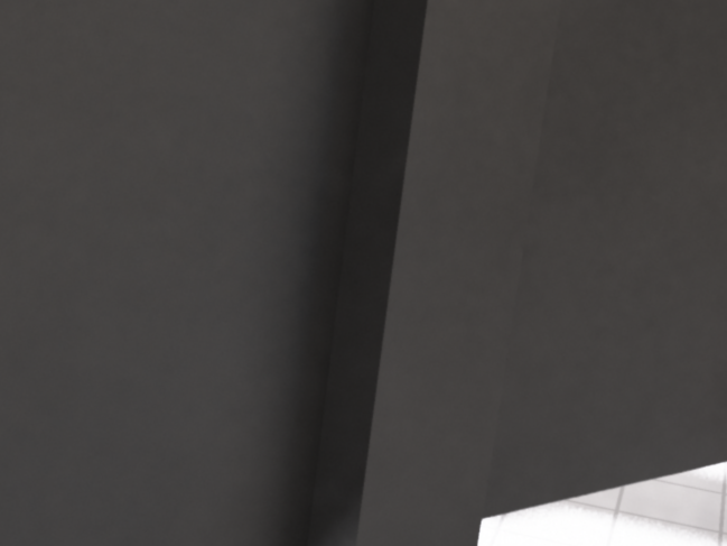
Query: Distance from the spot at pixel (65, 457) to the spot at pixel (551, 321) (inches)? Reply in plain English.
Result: I'd say 7.7 in.
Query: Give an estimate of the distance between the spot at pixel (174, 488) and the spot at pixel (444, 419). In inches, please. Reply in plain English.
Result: The distance is about 3.6 in.
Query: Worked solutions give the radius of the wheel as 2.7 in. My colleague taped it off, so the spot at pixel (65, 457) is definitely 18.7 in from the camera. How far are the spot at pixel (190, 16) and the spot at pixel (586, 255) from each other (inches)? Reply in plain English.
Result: It comes to 8 in.
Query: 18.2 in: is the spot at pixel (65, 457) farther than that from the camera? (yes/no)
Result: yes
